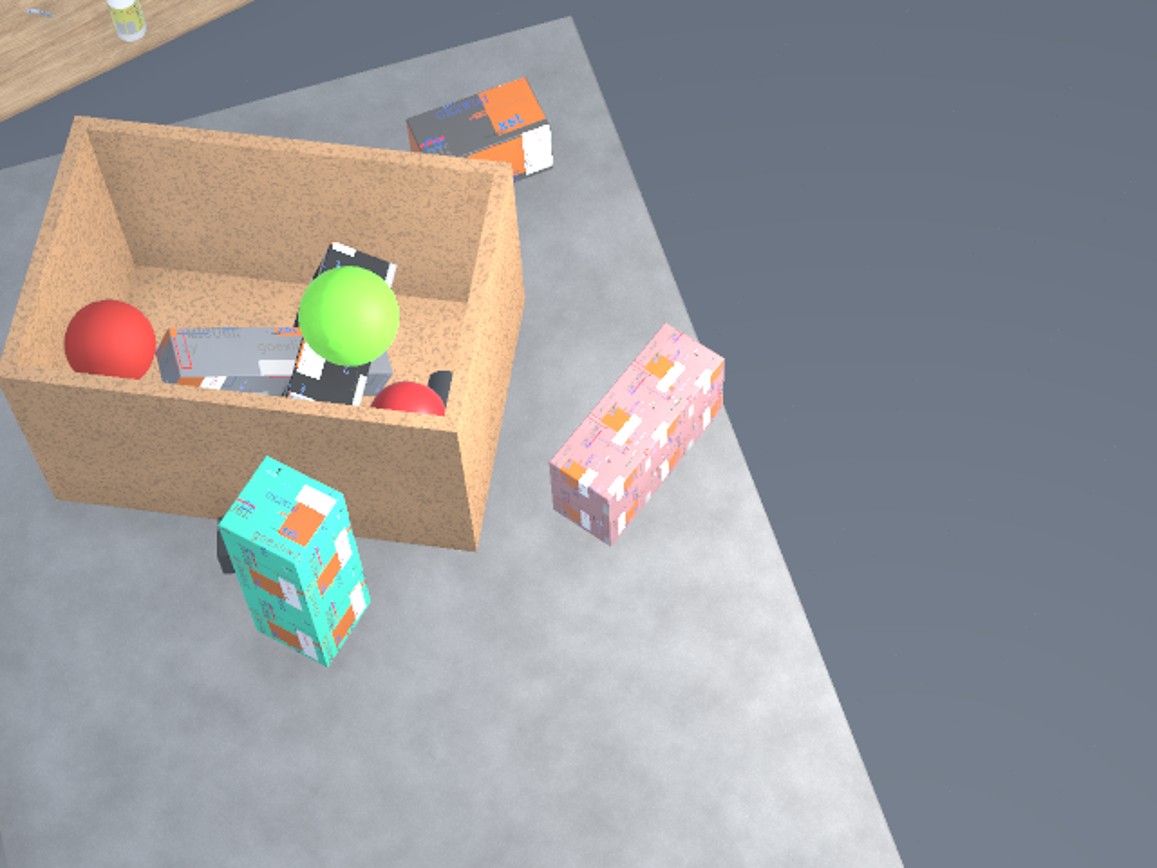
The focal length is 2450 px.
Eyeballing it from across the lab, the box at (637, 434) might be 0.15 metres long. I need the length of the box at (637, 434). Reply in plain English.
0.19 metres, roughly.
